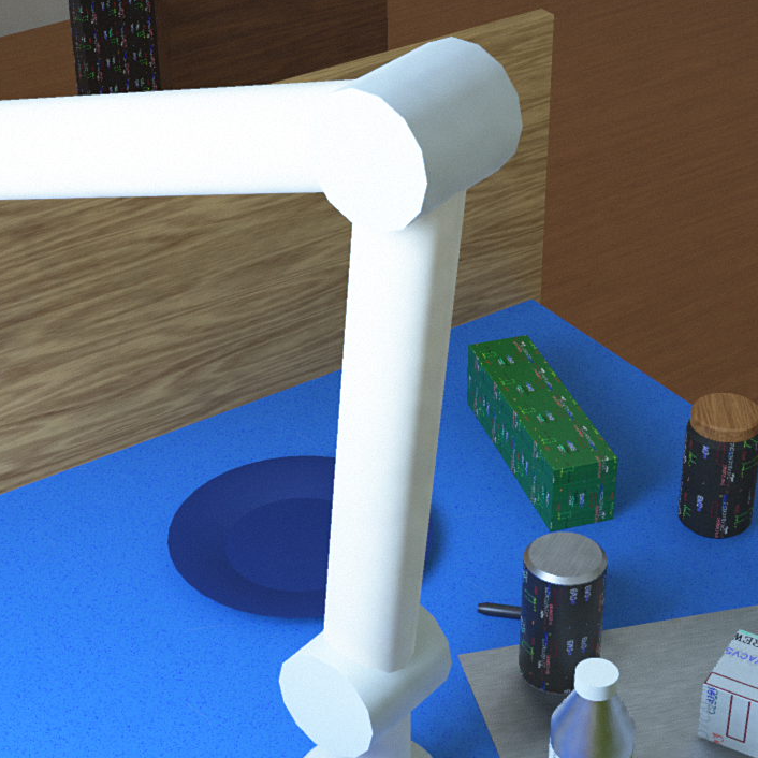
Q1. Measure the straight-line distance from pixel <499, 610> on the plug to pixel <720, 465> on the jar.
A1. 0.24 m.

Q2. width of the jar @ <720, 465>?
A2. 0.06 m.

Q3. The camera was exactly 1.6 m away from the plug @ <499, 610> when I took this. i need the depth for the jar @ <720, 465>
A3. 1.64 m.

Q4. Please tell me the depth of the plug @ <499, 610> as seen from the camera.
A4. 1.6 m.

